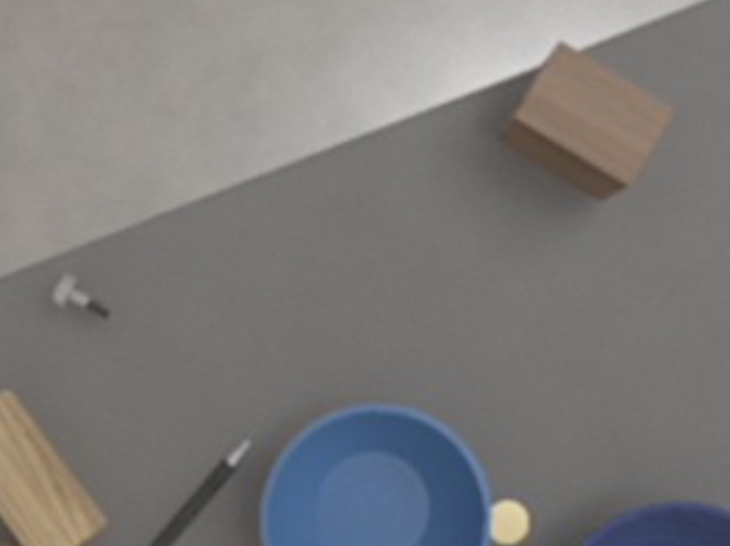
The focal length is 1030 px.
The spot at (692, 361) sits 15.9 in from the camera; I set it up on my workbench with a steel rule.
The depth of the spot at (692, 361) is 15.9 in.
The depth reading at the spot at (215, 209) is 15.8 in.
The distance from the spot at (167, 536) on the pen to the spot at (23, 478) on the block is 2.2 in.
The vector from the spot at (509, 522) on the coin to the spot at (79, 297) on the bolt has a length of 7.3 in.
